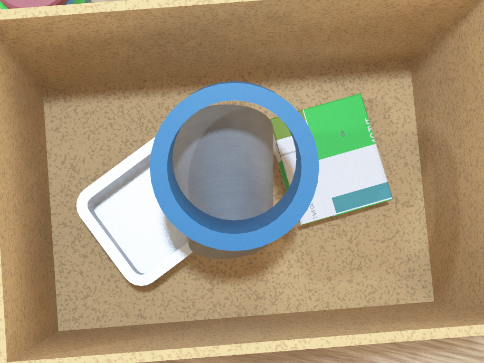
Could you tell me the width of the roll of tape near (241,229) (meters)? 0.095
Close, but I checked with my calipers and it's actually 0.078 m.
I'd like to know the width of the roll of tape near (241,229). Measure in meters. 0.078
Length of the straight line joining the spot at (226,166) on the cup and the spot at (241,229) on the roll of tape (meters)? 0.05
